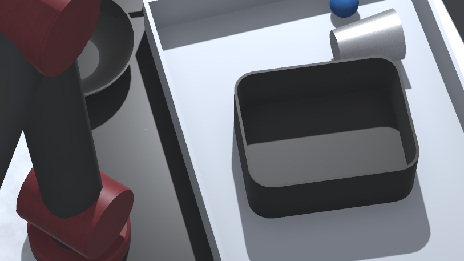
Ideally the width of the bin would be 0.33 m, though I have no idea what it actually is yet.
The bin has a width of 0.24 m.
